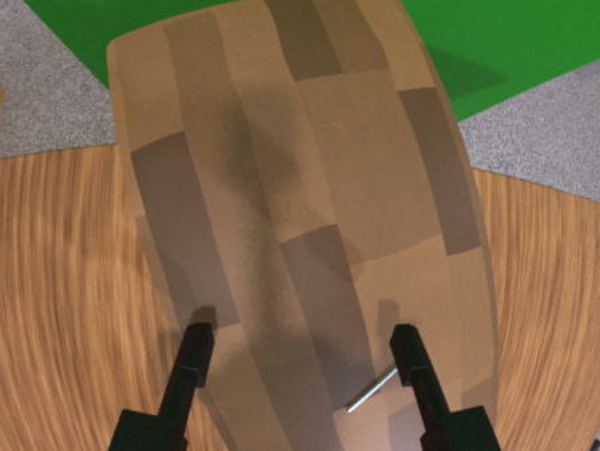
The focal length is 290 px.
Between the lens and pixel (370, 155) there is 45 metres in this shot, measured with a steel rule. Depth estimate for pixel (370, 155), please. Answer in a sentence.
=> About 0.18 metres, going by the photo. Is 45 metres a typo?
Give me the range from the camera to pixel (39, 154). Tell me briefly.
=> Around 0.14 metres.
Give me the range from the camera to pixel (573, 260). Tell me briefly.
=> 0.22 metres from the camera.
